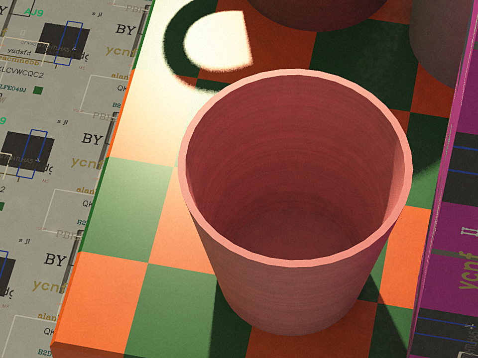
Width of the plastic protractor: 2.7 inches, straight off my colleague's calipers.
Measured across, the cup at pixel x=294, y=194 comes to 3.5 inches.
